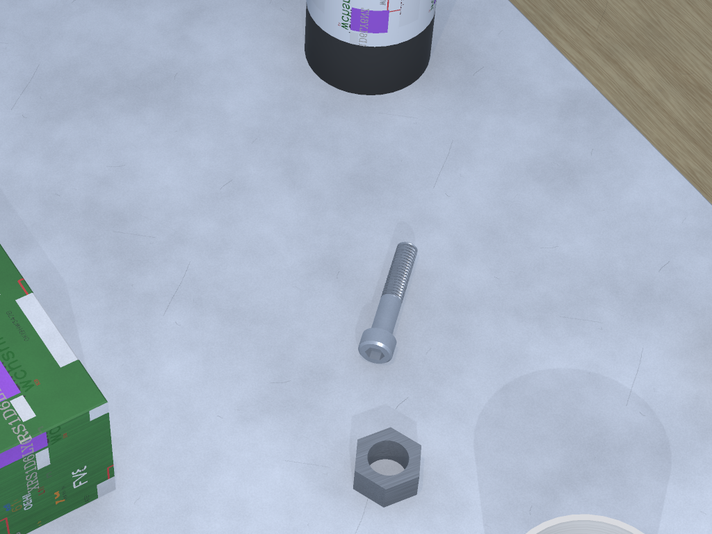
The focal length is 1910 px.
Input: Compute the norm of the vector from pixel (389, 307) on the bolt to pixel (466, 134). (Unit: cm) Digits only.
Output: 15
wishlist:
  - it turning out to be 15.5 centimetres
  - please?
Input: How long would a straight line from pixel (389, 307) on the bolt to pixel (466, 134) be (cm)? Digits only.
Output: 15
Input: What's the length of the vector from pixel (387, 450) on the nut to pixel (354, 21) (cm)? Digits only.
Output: 26.2
